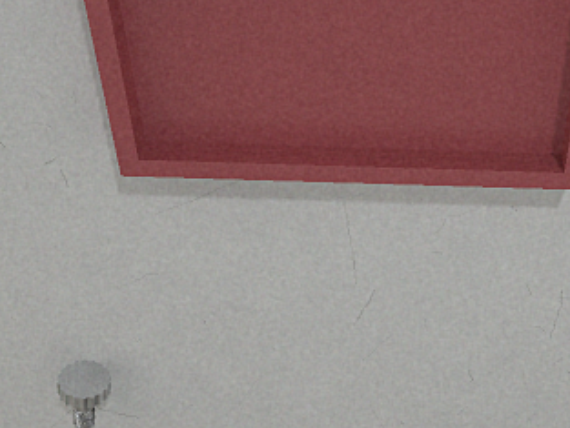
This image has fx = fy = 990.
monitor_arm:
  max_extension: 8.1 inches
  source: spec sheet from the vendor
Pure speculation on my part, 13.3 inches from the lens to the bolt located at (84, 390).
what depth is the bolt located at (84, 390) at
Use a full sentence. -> The distance from the camera to the bolt located at (84, 390) is 14.9 inches.
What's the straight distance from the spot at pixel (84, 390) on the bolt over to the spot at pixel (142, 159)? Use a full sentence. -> The segment joining the spot at pixel (84, 390) on the bolt and the spot at pixel (142, 159) has a length of 4.4 inches.
